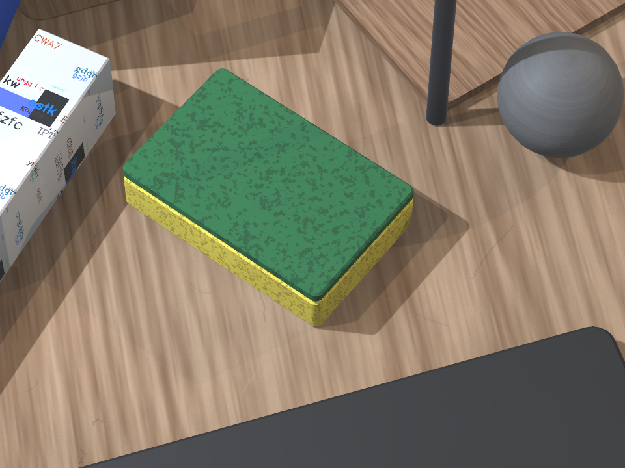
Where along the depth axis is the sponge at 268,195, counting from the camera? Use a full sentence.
The sponge at 268,195 sits 1090 millimeters from the camera.
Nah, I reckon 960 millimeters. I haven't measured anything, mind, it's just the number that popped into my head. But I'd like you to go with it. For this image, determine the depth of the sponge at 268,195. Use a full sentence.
The camera is separated from the sponge at 268,195 by 1090 millimeters.
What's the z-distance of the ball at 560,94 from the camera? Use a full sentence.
In camera coordinates, the ball at 560,94 has a depth of 1091 millimeters.
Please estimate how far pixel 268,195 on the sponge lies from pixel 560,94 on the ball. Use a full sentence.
The Euclidean distance from pixel 268,195 on the sponge to pixel 560,94 on the ball measures 136 millimeters.
